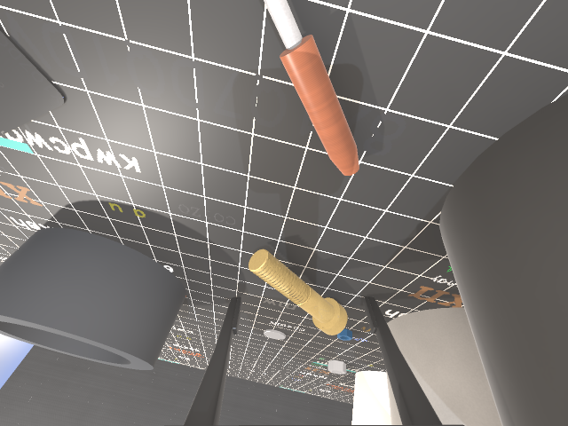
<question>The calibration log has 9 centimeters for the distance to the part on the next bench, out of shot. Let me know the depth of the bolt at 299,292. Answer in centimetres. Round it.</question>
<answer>12 centimeters.</answer>
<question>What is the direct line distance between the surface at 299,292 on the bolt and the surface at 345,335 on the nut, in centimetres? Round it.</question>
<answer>8 centimeters.</answer>
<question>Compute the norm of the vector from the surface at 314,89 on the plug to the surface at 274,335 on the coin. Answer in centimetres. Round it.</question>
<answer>21 centimeters.</answer>
